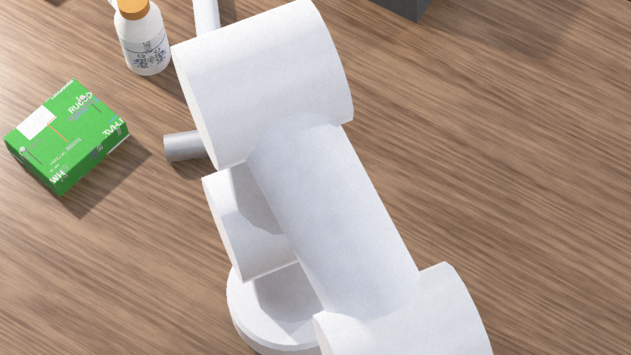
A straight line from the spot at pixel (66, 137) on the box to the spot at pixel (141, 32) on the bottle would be 0.12 m long.
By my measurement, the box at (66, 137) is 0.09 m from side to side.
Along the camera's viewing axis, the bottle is 1.49 m out.
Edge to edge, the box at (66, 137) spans 0.09 m.
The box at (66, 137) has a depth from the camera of 1.48 m.
